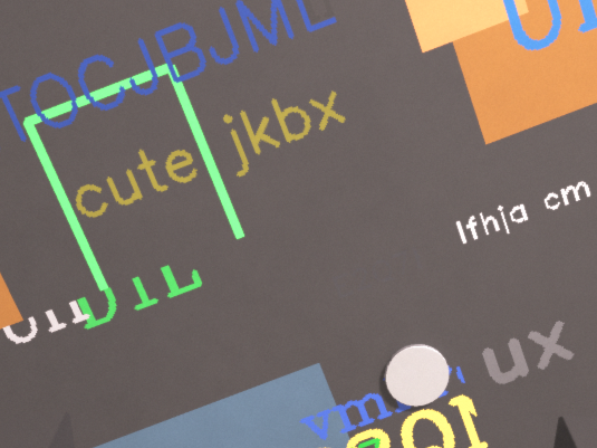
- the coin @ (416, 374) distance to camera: 9.6 inches
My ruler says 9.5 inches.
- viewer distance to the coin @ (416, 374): 9.5 inches
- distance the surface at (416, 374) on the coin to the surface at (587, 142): 3.4 inches
